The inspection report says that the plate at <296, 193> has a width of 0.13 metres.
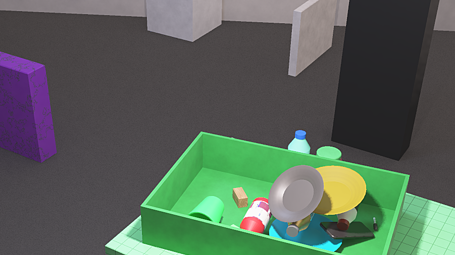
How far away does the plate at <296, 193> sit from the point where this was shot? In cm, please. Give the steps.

True span = 13.0 cm (as stated)
Opposite edges: (273, 216), (318, 171)
Apparent span = sqrt((318 - 273)^2 + (216 - 171)^2) = 64 px
Focal length: about 690 px
Depth = focal length * true span / apparent span = 690 * 13.0 / 64 = 140.2 cm
